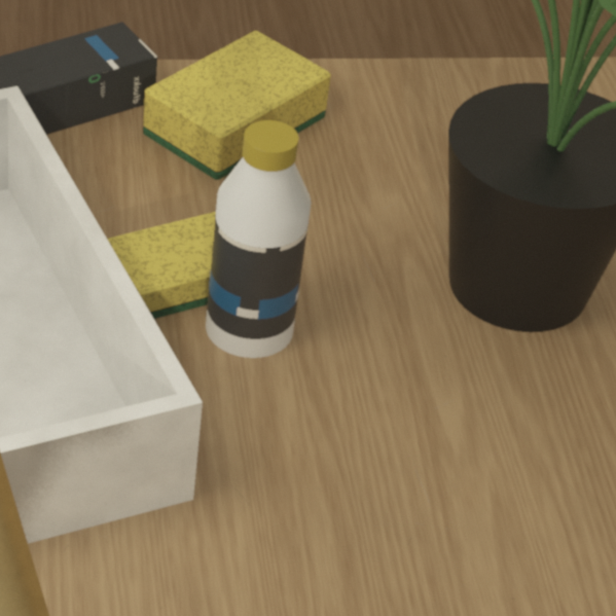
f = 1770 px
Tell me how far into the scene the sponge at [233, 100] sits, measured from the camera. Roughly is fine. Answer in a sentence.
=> The sponge at [233, 100] has a depth from the camera of 1.18 metres.
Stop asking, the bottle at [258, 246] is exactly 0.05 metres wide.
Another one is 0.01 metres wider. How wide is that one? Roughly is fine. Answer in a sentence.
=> Going by the figure you gave, it's 0.06 metres.
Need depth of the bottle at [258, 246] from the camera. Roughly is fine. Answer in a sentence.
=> Measured from the camera, the bottle at [258, 246] is 0.97 metres away.
